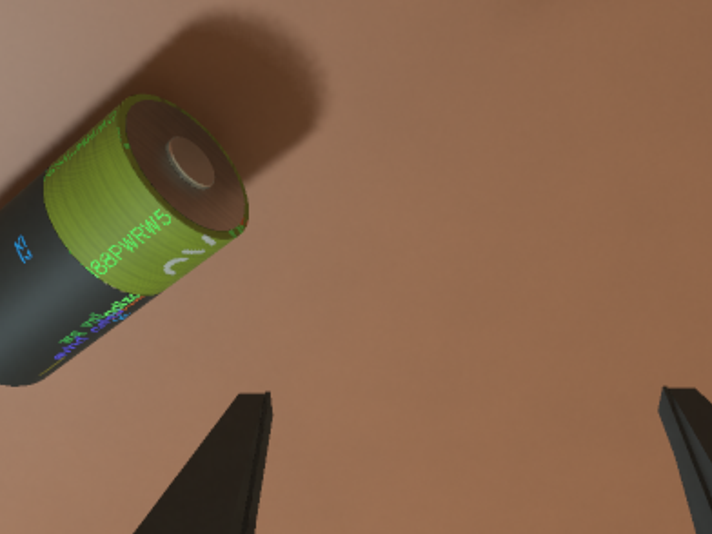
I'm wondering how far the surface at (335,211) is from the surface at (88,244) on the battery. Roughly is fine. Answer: I'd say 0.06 m.
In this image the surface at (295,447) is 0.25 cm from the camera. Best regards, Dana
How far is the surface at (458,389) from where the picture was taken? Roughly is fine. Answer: The surface at (458,389) sits about 0.24 m away.
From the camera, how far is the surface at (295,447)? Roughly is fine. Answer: I think there's been a mix-up: it looks like 0.25 m, not 0.25 cm.
